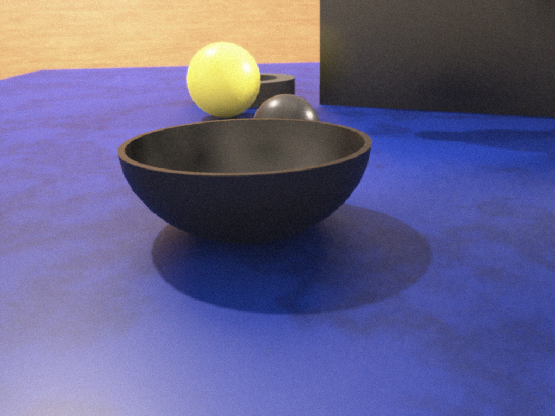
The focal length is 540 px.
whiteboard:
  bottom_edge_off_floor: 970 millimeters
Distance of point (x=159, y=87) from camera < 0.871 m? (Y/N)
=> Y
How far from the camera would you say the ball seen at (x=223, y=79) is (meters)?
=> 0.46 m
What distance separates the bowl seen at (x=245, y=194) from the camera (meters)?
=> 0.182 m
